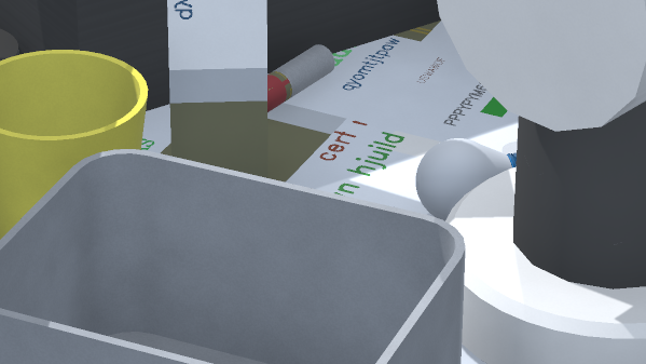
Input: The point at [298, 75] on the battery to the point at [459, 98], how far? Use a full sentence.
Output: A string stretched from the point at [298, 75] on the battery to the point at [459, 98] would measure 7.3 centimeters.
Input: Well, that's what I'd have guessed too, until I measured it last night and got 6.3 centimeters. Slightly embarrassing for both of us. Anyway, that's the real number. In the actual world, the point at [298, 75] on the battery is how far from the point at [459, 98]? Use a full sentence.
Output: Taking depth into account, the point at [298, 75] on the battery and the point at [459, 98] are 6.3 centimeters apart.
